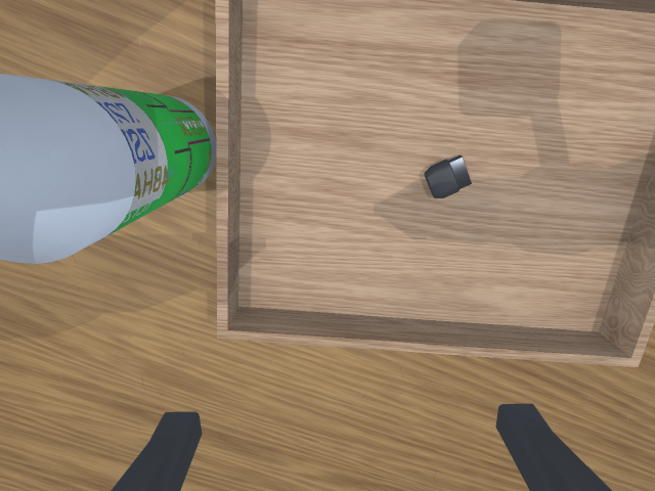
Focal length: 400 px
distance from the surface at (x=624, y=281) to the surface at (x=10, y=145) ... 385 mm
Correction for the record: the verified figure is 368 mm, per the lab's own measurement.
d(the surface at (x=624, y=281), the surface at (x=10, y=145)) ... 368 mm
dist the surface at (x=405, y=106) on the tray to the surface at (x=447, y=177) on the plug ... 55 mm
